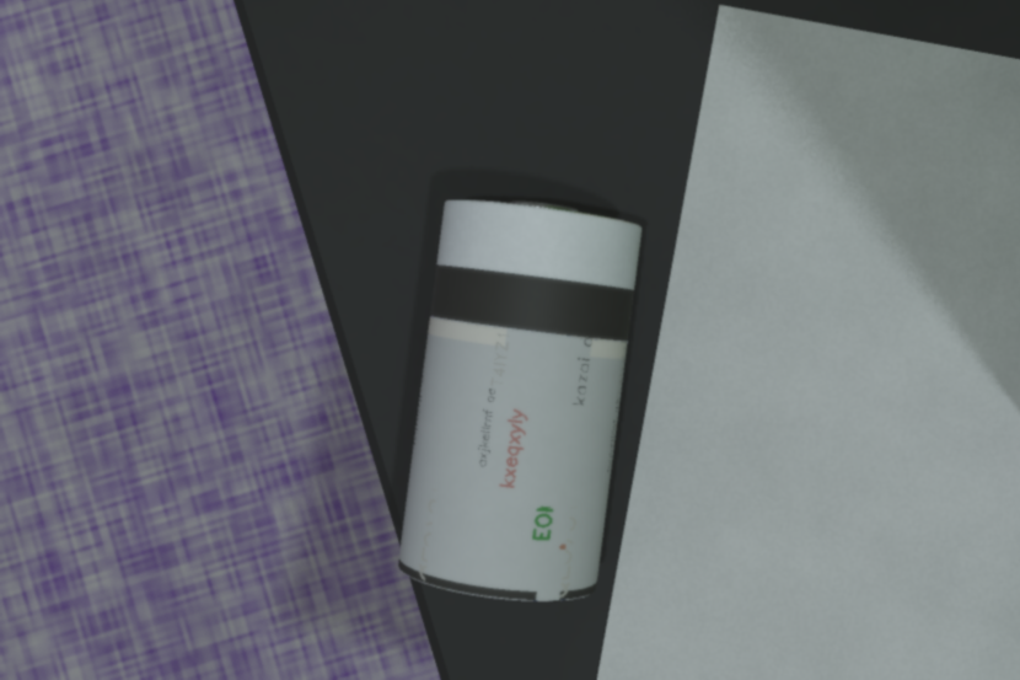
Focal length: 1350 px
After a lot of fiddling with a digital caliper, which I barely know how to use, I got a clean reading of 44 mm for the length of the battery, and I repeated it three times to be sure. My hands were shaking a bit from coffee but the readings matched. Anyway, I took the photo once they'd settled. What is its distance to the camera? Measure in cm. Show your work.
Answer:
Physical span: about 4.4 cm (given)
Opposite edges: (494, 596), (544, 203)
Apparent span = sqrt((544 - 494)^2 + (596 - 203)^2) = 396 px
Depth = focal length * physical span / apparent span = 1350 * 4.4 / 396 = 15.0 cm
